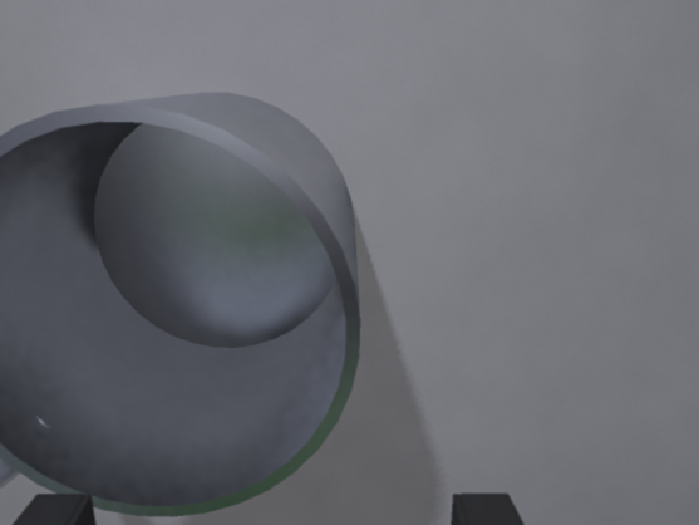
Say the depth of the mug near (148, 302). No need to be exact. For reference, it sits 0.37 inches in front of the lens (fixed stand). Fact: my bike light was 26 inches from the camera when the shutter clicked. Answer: I think there's been a mix-up: it looks like 8 inches, not 0.37 inches.
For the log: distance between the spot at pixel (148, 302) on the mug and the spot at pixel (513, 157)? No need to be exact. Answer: Approx. 5 inches
